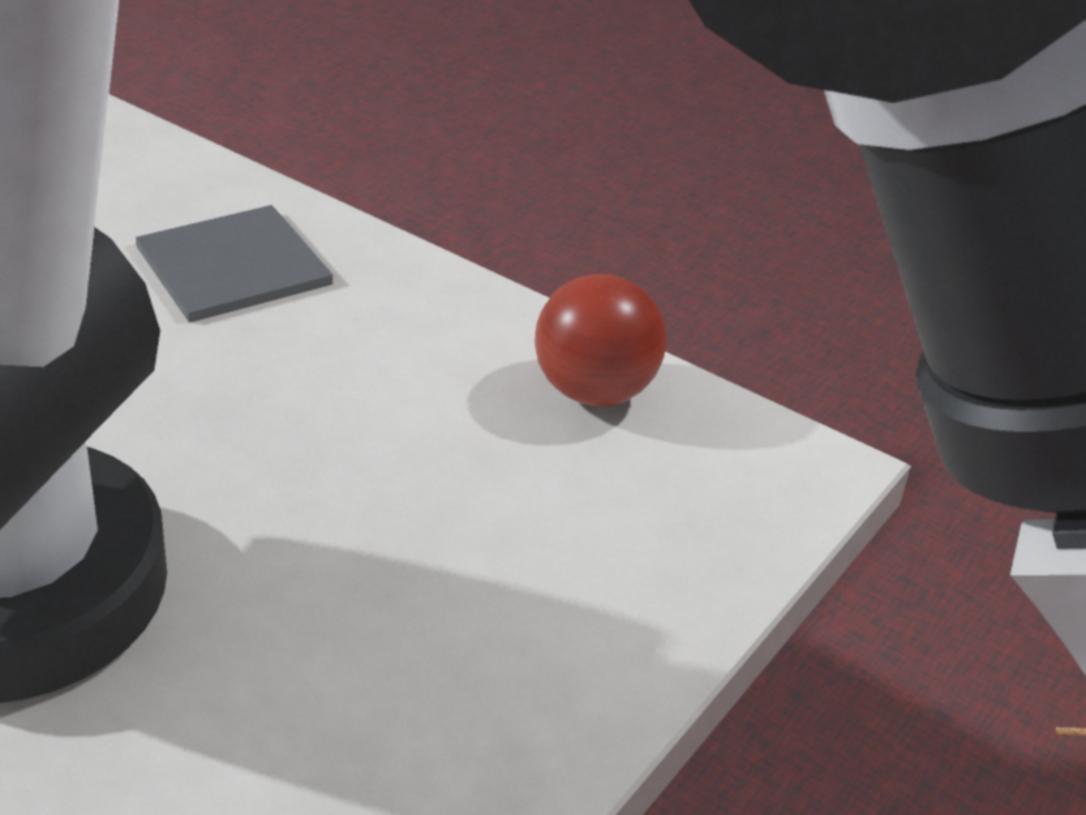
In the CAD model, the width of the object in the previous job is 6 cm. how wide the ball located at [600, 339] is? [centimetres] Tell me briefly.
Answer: For the ball located at [600, 339], the width is 6.6 cm.
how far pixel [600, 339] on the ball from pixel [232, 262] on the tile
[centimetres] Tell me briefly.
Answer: Between pixel [600, 339] on the ball and pixel [232, 262] on the tile, the distance is 24.7 cm.
